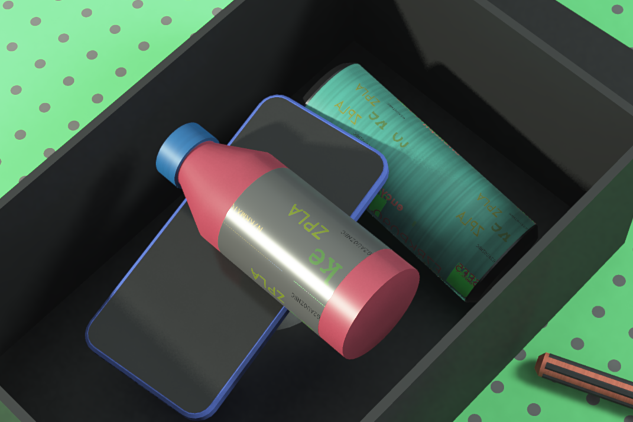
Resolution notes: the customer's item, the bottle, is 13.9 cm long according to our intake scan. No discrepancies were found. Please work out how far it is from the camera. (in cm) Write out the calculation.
True span = 13.9 cm (from the question)
Opposite edges: (169, 137), (394, 325)
Span in pixels = sqrt((394 - 169)^2 + (325 - 137)^2) = 293 px
Focal length: about 1450 px
Distance from the camera = focal length * true span / span in pixels = 1450 * 13.9 / 293 = 68.8 cm
